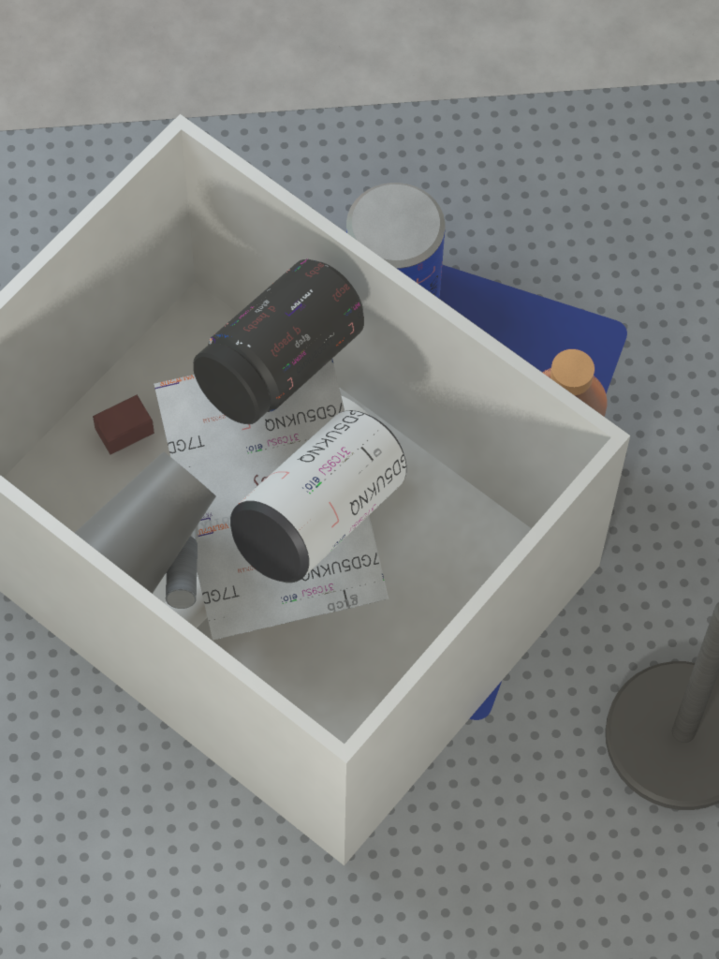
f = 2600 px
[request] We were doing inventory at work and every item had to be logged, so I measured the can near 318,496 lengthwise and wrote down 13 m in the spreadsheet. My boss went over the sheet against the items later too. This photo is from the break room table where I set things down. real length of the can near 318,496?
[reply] Roughly 13 cm. The 13 m figure must have the wrong number or unit.
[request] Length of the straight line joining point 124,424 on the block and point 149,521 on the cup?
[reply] roughly 22 cm
